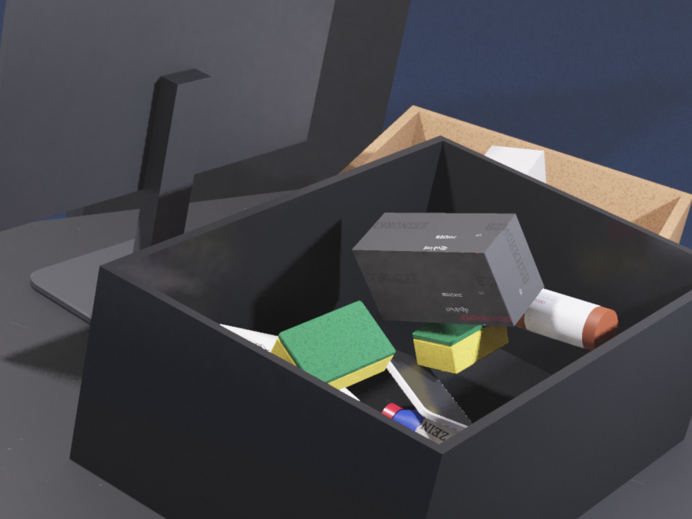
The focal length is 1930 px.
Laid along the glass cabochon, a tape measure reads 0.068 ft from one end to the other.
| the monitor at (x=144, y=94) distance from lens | 7 ft |
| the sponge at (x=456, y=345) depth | 7 ft |
